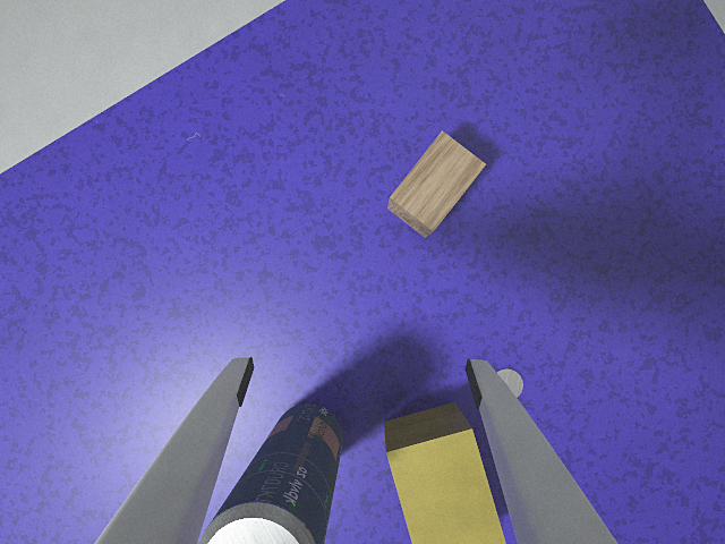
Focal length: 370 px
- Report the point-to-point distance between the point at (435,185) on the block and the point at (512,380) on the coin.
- 6.2 inches
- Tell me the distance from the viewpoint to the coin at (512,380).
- 11.1 inches
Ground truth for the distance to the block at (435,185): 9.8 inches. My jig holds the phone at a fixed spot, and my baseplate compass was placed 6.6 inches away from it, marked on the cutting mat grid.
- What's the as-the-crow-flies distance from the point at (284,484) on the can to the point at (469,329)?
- 6.8 inches
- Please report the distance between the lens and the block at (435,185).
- 9.8 inches
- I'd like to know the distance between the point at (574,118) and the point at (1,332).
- 18.9 inches
